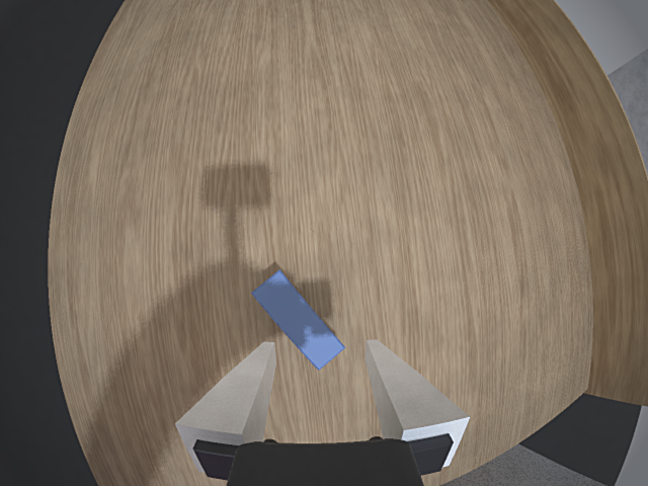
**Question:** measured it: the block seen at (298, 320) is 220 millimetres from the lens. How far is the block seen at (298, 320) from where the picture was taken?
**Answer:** The block seen at (298, 320) is at a depth of 220 millimetres.

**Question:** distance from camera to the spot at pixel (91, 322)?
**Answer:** The camera is separated from the spot at pixel (91, 322) by 207 millimetres.

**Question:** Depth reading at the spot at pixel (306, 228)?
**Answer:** Along the camera's viewing axis, the spot at pixel (306, 228) is 263 millimetres out.

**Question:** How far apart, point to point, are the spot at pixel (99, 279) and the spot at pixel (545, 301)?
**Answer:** The segment joining the spot at pixel (99, 279) and the spot at pixel (545, 301) has a length of 569 millimetres.

